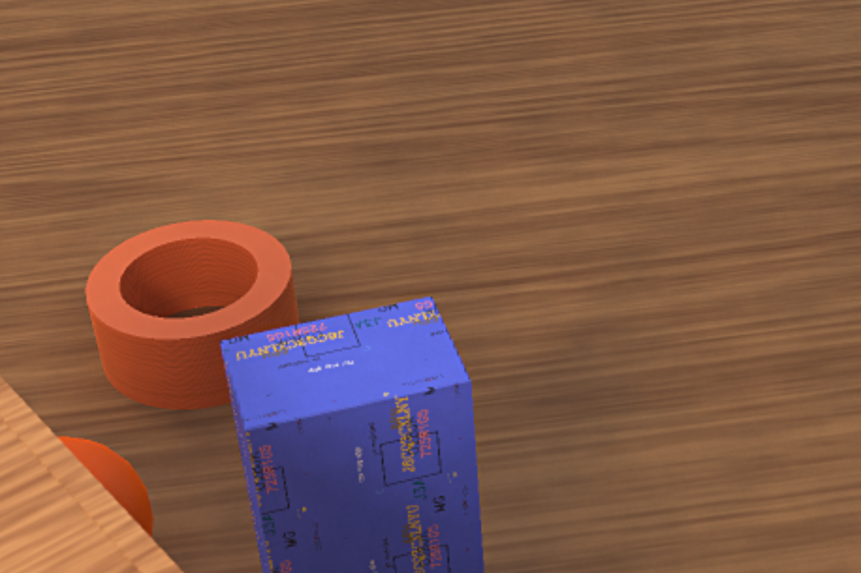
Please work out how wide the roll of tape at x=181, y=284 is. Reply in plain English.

Width-wise, the roll of tape at x=181, y=284 comes in at 108 mm.

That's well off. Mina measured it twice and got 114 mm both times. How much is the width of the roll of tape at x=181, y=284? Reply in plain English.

The width across the roll of tape at x=181, y=284 works out to 114 mm.

